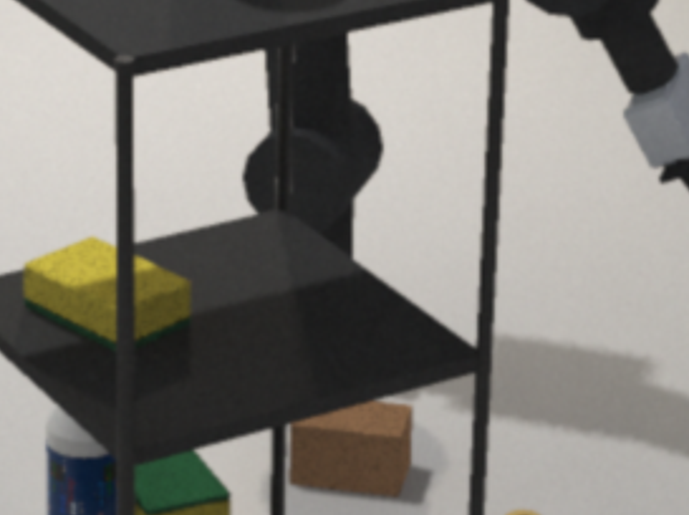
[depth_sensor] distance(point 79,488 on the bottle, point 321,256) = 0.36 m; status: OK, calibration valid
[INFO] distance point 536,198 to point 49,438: 0.96 m.
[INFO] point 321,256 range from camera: 2.81 m.
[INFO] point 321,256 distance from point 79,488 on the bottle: 0.36 m.
